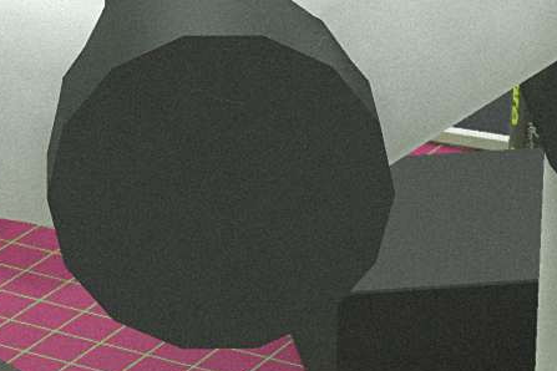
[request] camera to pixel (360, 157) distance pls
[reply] 745 mm
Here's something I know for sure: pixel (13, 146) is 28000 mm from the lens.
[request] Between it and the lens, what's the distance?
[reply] That 28000 mm doesn't fit this picture. I'd estimate 772 mm.
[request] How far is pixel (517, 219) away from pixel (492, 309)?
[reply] 56 mm
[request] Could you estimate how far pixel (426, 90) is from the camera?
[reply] 777 mm
